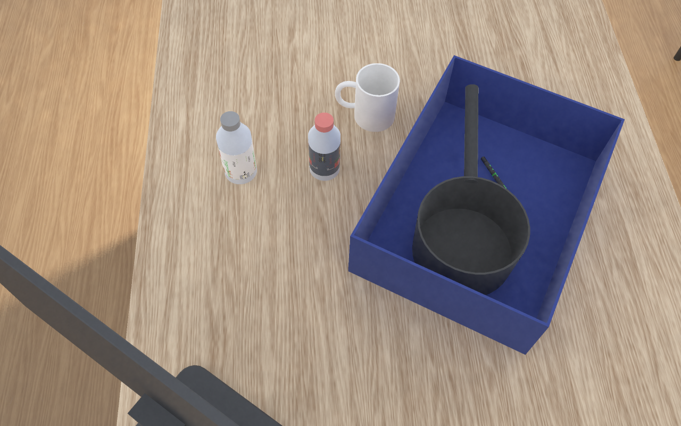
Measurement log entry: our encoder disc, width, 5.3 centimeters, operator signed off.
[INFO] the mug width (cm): 9.9
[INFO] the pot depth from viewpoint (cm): 108.1
